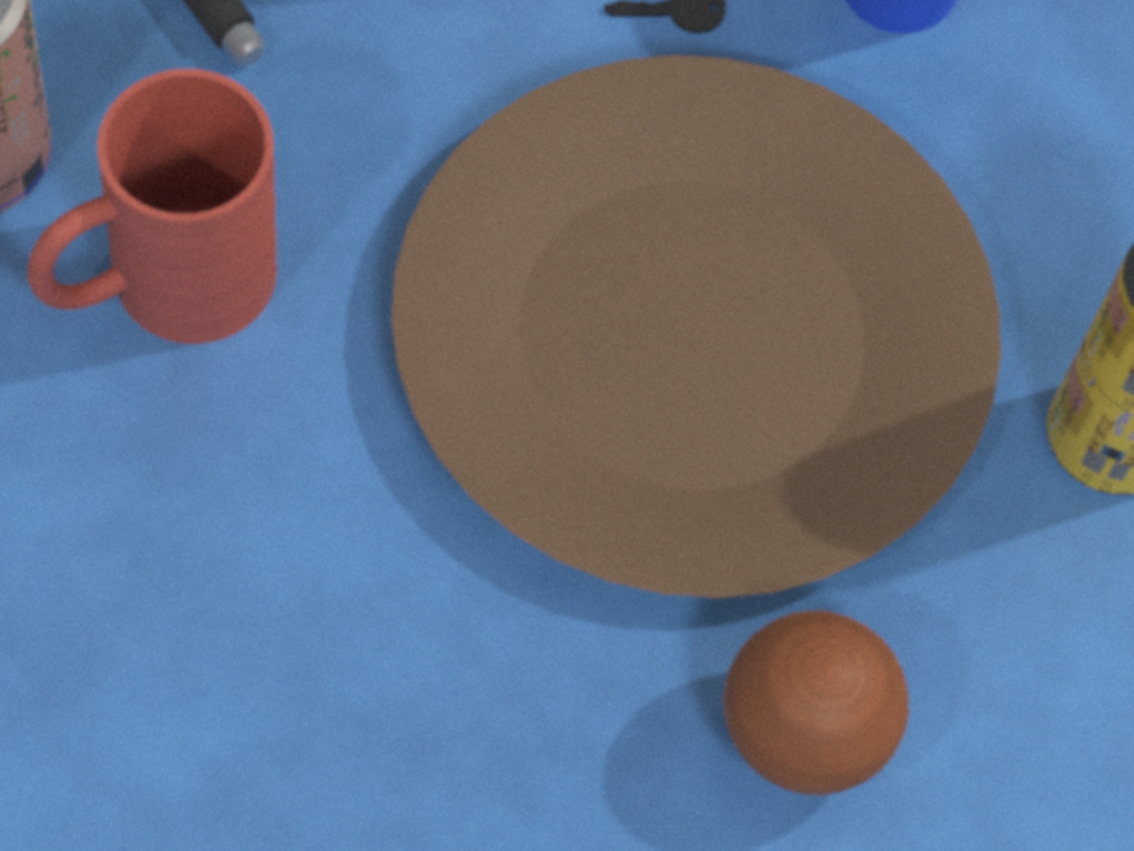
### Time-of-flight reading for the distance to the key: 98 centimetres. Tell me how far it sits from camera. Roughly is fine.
98 centimetres

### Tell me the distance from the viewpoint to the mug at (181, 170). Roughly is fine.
93 centimetres

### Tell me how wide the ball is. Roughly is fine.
5 centimetres

